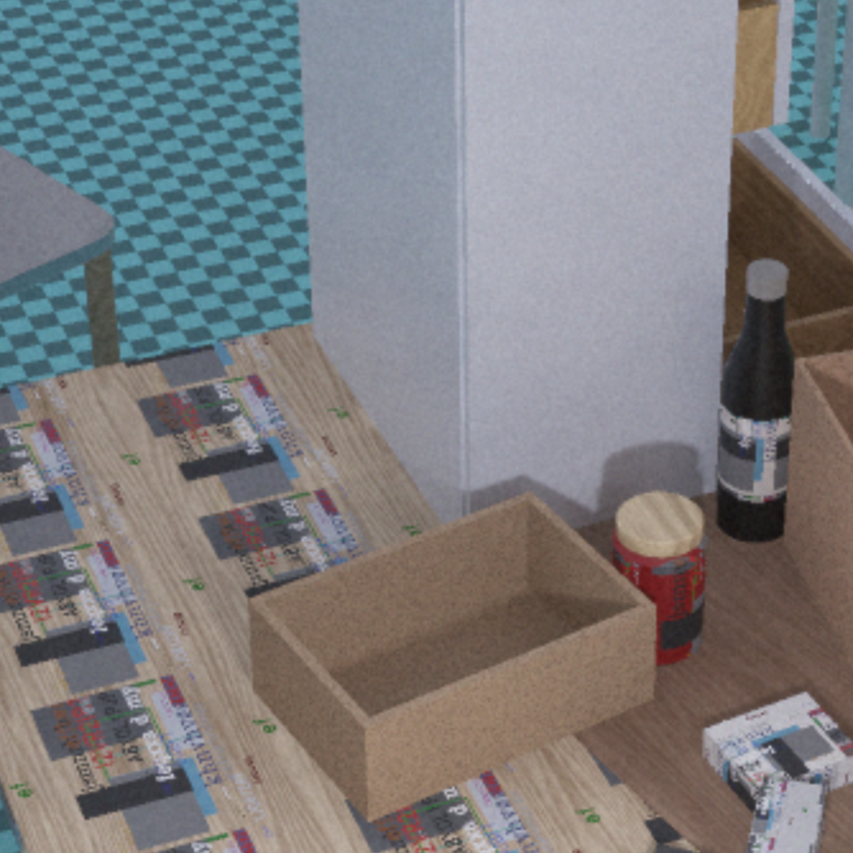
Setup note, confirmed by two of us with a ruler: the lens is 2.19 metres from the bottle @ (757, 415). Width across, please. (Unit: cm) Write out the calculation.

Depth = 219.0 cm (as stated)
Edge pixels: (721, 399), (789, 403)
Apparent size = √((789 − 721)² + (403 − 399)²) = 68 px
Focal length ≈ 2910 px
Real size = depth × apparent size / focal length = 219.0 × 68 / 2910 = 5.1 cm
